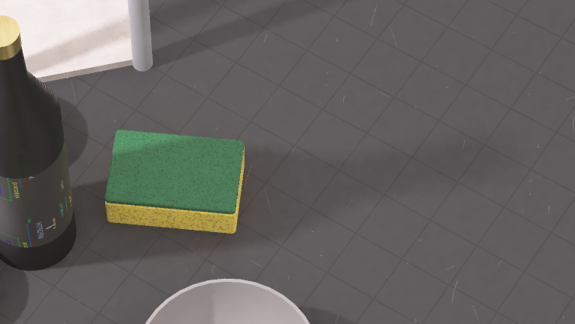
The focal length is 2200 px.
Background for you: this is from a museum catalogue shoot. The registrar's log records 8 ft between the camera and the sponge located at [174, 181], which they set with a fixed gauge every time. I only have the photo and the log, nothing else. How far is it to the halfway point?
4 ft
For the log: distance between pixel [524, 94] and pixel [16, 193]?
2 ft
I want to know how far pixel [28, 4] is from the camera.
9 ft
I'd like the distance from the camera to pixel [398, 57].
9 ft
